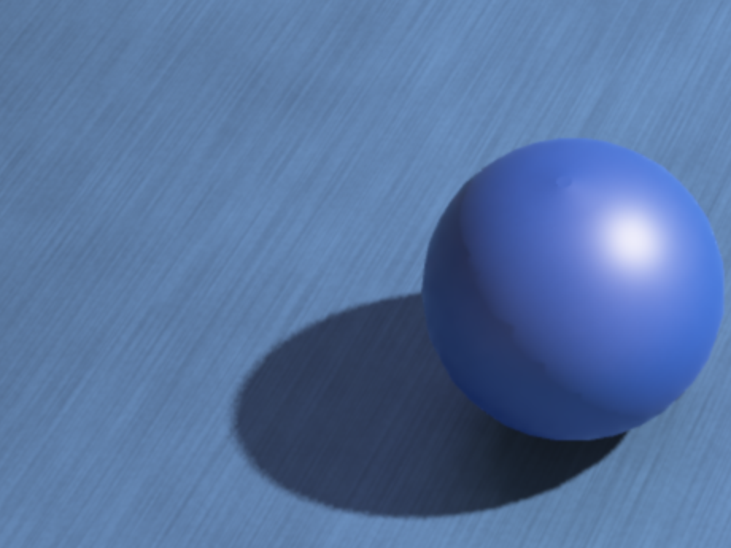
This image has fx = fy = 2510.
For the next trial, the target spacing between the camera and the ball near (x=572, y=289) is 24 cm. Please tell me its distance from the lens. Around 31.1 cm.
